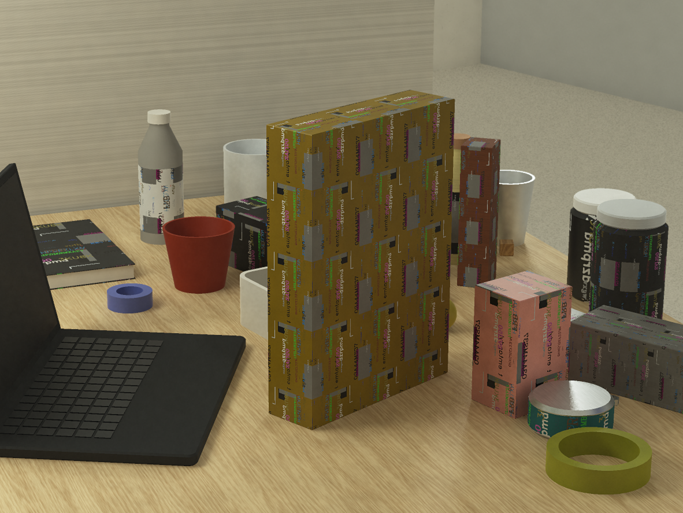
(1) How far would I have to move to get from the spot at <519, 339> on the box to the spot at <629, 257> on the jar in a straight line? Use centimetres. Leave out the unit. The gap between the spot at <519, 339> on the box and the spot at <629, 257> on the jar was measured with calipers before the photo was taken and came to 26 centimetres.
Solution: 26
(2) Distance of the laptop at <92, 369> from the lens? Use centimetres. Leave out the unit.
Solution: 181
